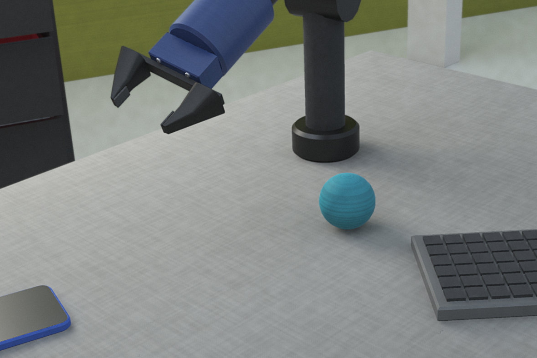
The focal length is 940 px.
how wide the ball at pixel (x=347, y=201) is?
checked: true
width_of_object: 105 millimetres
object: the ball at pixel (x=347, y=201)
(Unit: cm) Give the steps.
Real size = 10.5 cm, as given
Answer: 10.5 cm
